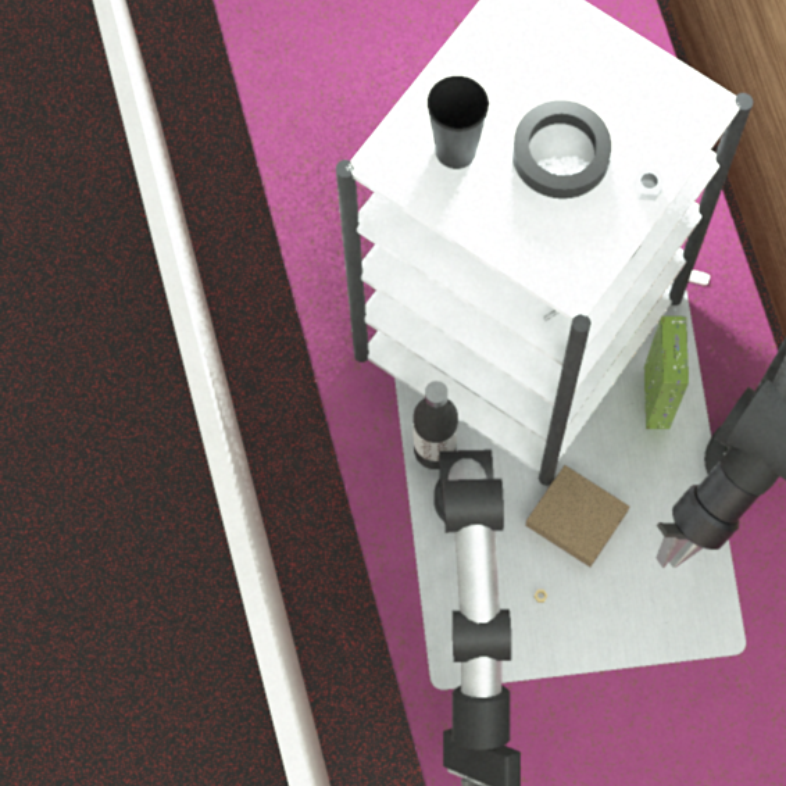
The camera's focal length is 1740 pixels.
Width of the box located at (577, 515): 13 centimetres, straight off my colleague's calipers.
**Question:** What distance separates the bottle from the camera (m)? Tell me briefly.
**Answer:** The bottle is at a depth of 2.76 m.

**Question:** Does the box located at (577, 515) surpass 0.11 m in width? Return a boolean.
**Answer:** True

